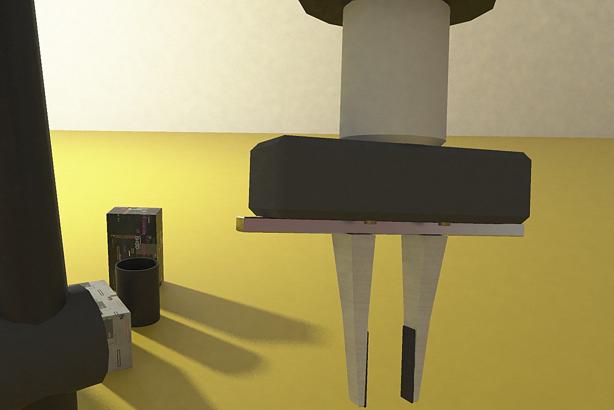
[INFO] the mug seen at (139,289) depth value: 113.5 centimetres.
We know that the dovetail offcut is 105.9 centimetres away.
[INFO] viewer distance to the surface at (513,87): 434.3 centimetres.
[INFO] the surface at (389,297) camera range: 133.6 centimetres.
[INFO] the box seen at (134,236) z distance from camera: 130.3 centimetres.
